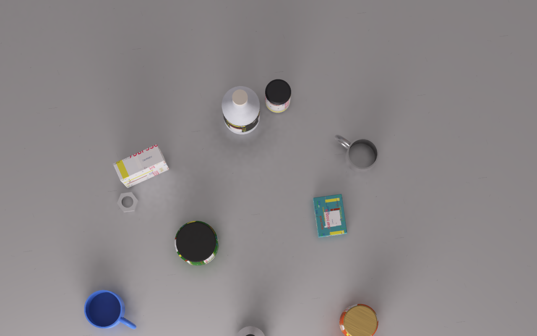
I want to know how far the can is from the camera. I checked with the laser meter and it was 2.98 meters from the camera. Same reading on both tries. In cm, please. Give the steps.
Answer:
Depth: about 298.0 cm (from the question)
So the depth is 298.0 cm.
